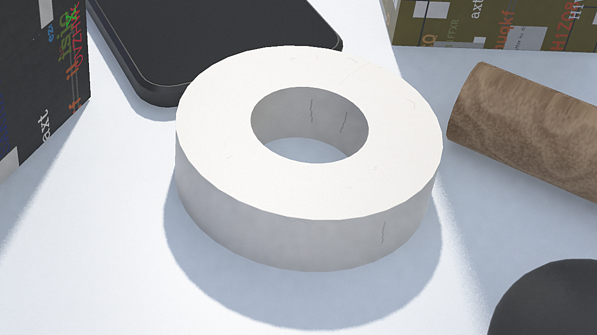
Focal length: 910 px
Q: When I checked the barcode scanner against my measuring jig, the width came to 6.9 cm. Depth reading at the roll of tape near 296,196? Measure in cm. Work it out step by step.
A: Real span: about 6.8 cm
Opposite edges: (175, 130), (432, 187)
Span in pixels = sqrt((432 - 175)^2 + (187 - 130)^2) = 263 px
Depth = focal length * real span / span in pixels = 910 * 6.8 / 263 = 23.5 cm
